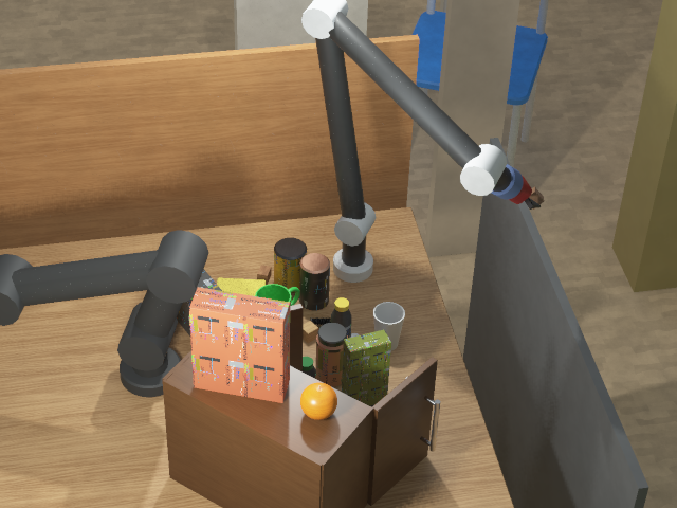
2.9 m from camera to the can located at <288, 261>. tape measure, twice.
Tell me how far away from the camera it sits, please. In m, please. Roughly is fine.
2.9
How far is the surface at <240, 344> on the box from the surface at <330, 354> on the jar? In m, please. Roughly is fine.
0.4
